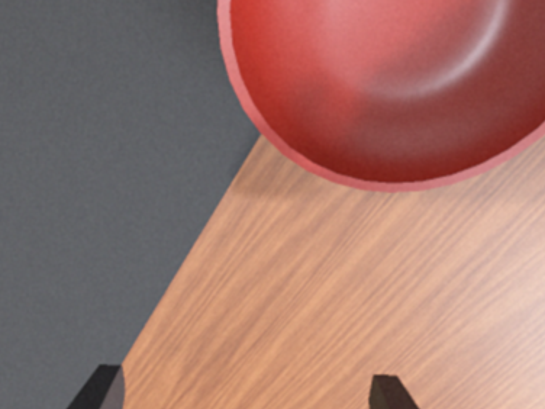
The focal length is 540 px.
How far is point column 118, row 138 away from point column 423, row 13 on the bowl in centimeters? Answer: approx 10.2cm
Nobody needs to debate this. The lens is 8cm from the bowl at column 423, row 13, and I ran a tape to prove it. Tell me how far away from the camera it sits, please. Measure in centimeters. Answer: From what you told me, 8cm.
